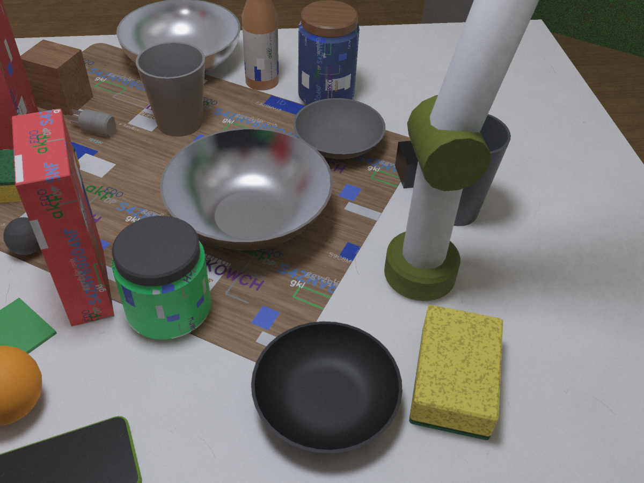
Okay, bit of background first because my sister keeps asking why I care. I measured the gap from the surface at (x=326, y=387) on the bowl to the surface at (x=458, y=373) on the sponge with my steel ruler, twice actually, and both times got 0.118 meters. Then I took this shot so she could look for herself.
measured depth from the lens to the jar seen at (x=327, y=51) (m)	0.834
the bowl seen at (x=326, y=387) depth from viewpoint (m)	0.606
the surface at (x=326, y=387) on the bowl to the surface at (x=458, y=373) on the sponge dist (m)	0.118
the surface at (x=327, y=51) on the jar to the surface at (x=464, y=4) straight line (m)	1.762
